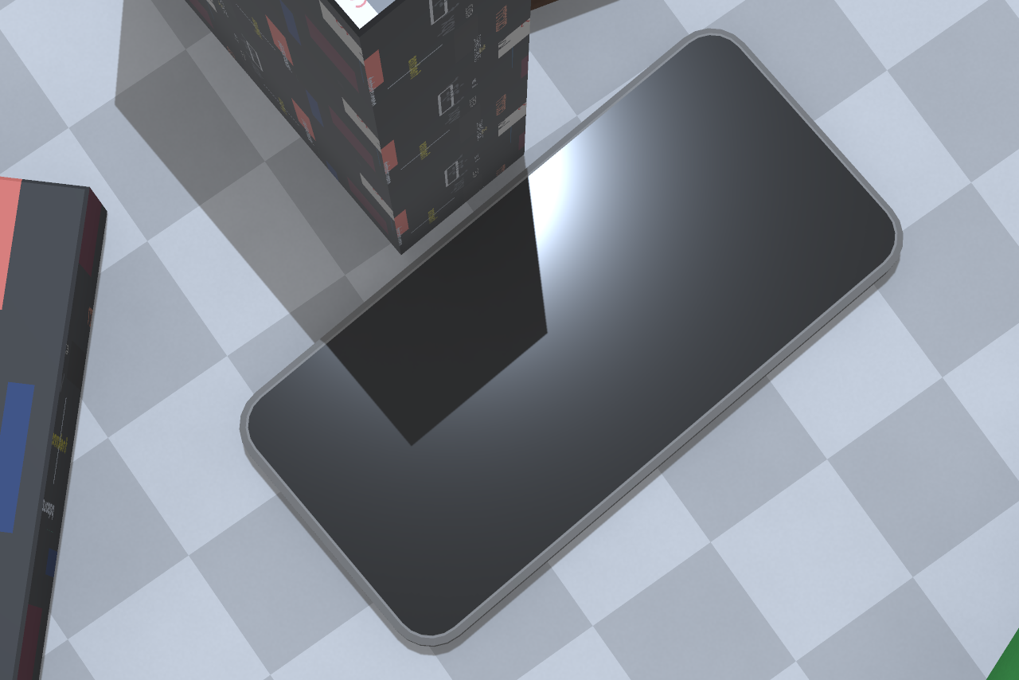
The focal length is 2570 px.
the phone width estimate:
7 cm
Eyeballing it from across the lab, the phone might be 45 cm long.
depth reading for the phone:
55 cm
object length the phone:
14 cm
